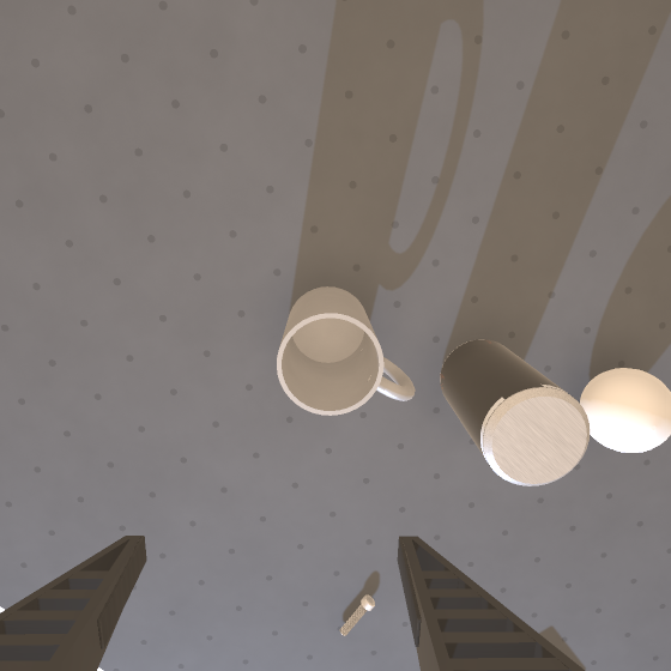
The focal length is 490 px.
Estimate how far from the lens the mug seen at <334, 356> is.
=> About 40.5 cm.
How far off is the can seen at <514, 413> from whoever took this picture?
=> About 29.4 cm.
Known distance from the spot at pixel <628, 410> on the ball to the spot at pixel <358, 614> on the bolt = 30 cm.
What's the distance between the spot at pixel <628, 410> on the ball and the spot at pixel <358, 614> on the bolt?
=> 30 cm.
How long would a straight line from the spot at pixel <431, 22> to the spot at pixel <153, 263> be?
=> About 27 cm.
